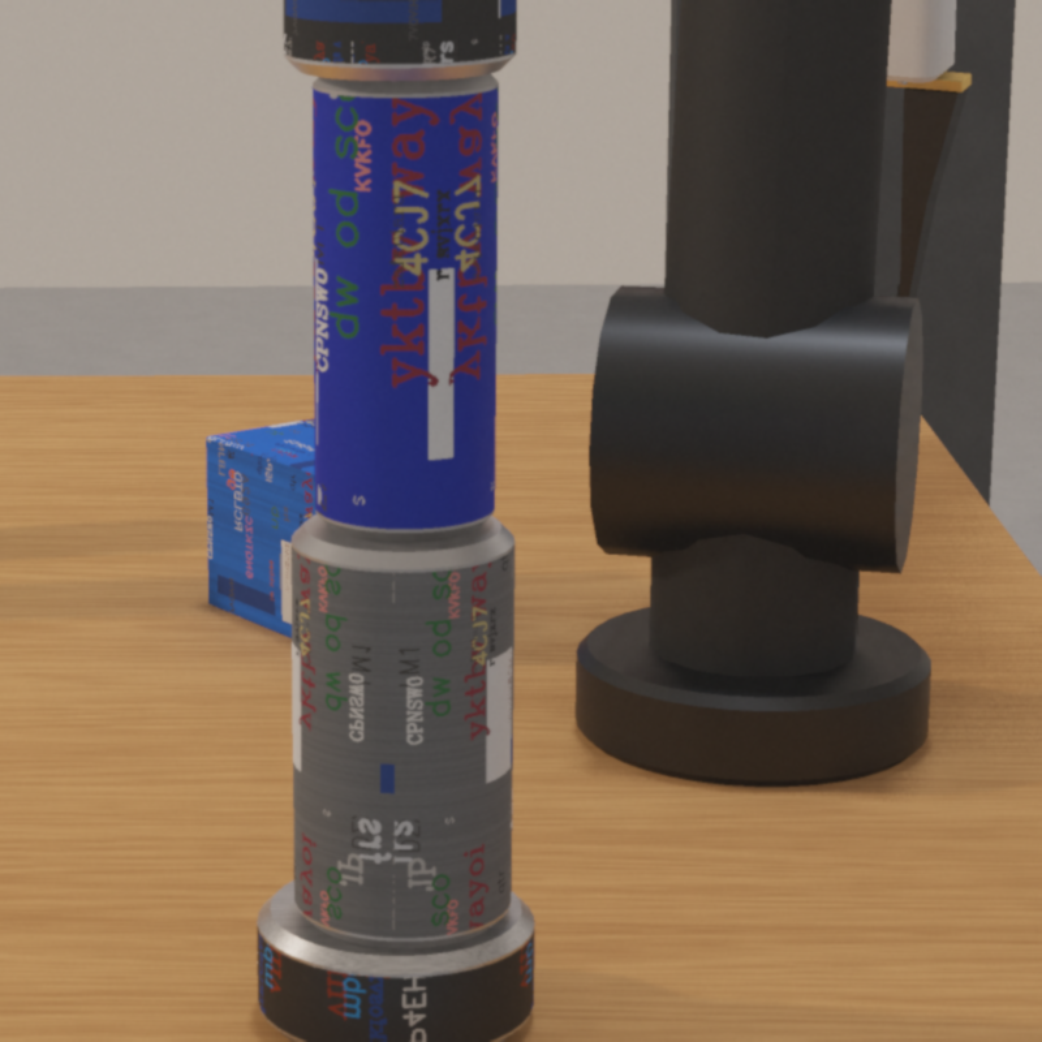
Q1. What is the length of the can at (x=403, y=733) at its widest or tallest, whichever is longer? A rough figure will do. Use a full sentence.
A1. The span of the can at (x=403, y=733) along its longest direction is 12 centimetres.

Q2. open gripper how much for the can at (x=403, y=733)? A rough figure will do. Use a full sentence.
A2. The physical width of the can at (x=403, y=733) comes out to 6 centimetres.

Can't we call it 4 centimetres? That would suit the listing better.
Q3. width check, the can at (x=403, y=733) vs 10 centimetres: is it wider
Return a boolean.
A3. False

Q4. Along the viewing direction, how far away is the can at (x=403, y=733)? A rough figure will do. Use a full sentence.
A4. The depth of the can at (x=403, y=733) is 89 centimetres.

